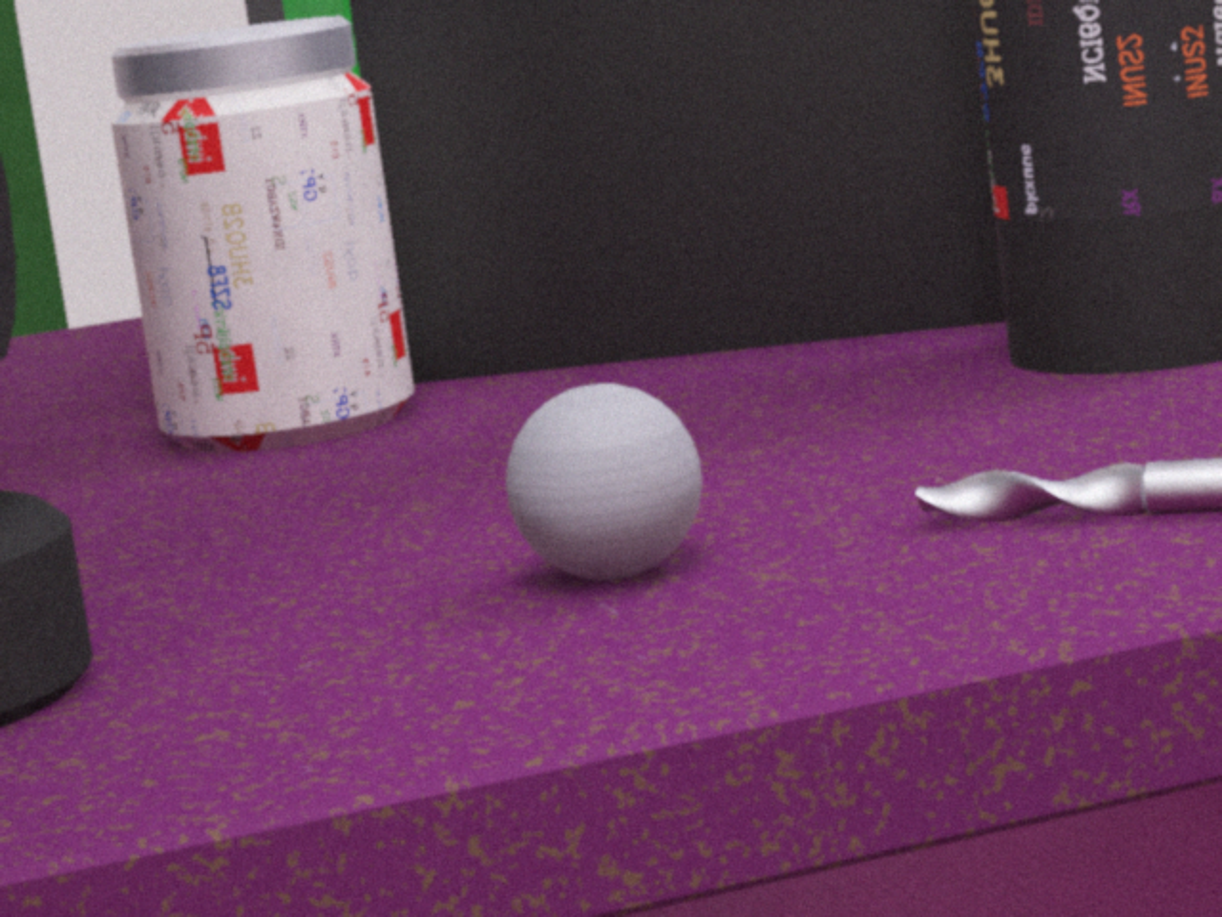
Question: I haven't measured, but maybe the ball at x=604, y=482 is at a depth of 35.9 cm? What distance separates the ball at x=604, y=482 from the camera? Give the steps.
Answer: Actual size: about 3.9 cm
Edges: (516, 438), (690, 525)
Apparent size = sqrt((690 - 516)^2 + (525 - 438)^2) = 195 px
Focal length: about 2970 px
Depth = focal length * actual size / apparent size = 2970 * 3.9 / 195 = 59.4 cm
